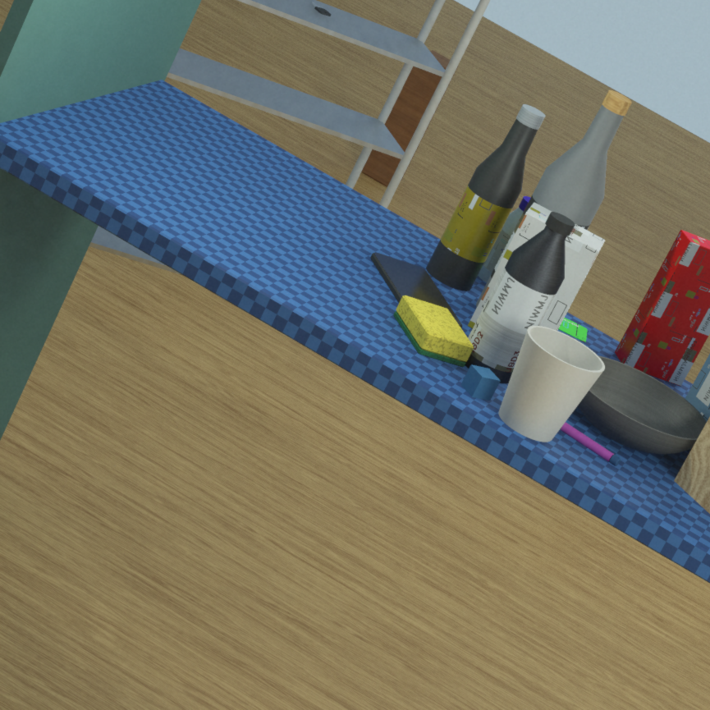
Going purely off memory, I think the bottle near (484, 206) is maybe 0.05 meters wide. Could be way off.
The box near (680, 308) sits 2.99 meters from the camera.
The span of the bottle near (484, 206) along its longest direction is 0.24 meters.
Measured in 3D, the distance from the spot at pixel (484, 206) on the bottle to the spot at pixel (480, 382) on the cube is 0.34 meters.
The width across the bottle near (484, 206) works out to 0.06 meters.
